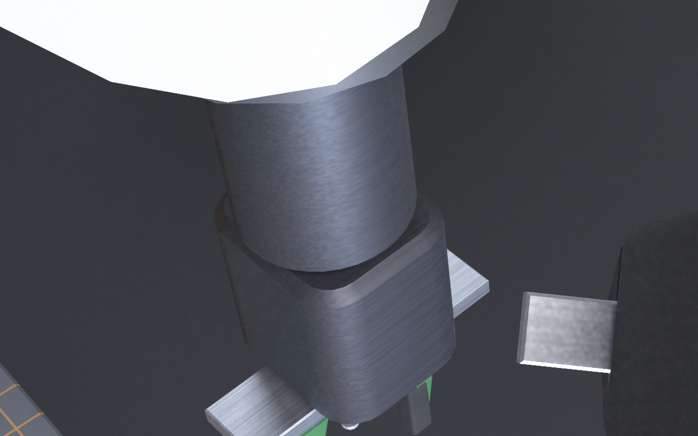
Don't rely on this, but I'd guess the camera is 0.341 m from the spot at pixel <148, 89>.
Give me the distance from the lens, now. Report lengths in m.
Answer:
2.155 m
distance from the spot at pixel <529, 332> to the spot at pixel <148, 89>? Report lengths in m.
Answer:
1.948 m
